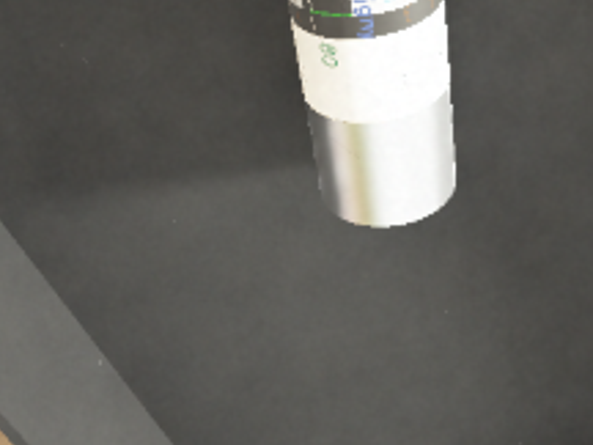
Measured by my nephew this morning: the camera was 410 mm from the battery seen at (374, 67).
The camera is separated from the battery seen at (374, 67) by 410 mm.
